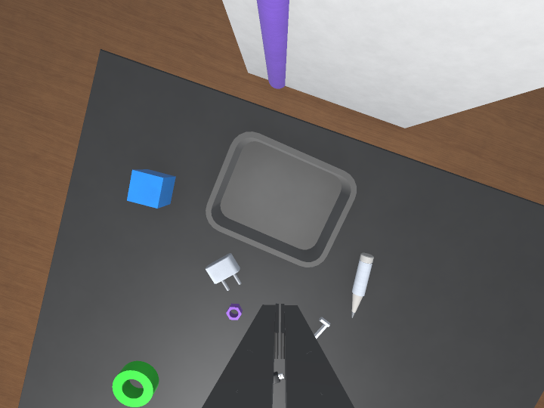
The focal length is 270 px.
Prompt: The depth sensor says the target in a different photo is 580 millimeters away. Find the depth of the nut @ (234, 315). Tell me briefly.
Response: Close to 388 millimeters.

